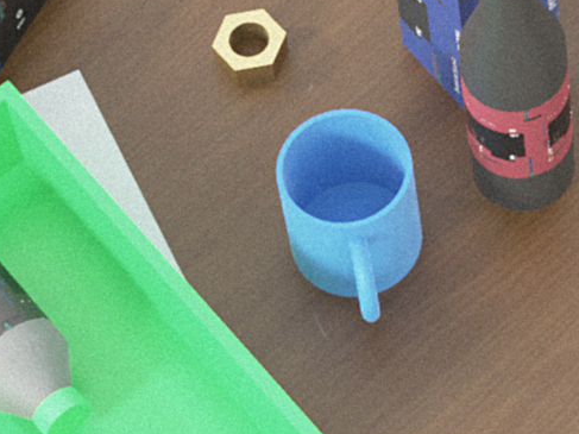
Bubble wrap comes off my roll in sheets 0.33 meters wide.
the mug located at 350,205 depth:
2.27 meters.
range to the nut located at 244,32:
2.32 meters.
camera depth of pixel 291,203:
2.18 meters.
